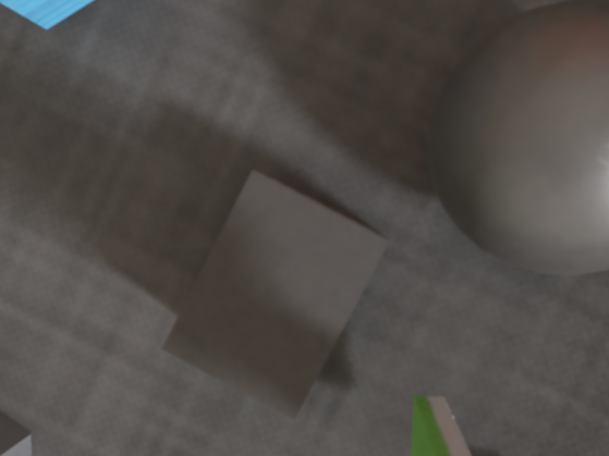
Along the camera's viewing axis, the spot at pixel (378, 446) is 12 cm out.
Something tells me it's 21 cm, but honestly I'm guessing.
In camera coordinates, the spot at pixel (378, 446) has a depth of 12 cm.
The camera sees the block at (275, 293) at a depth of 10 cm.
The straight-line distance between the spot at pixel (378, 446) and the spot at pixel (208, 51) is 9 cm.
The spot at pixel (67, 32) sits 12 cm from the camera.
